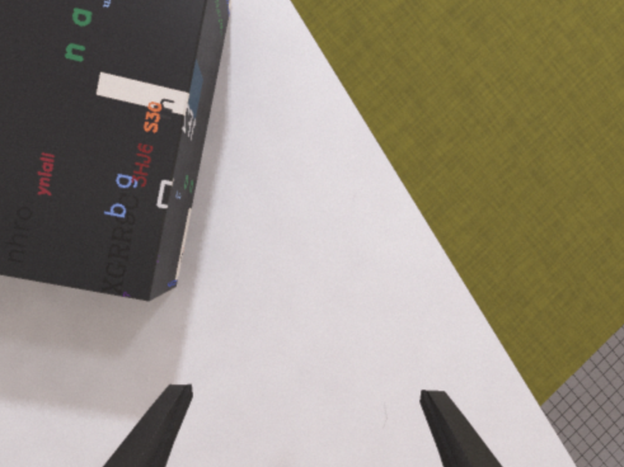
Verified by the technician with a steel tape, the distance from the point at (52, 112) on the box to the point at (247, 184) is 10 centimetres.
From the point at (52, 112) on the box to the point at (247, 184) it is 10 centimetres.
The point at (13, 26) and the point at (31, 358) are 16.8 centimetres apart.
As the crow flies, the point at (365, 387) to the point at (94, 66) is 22 centimetres.
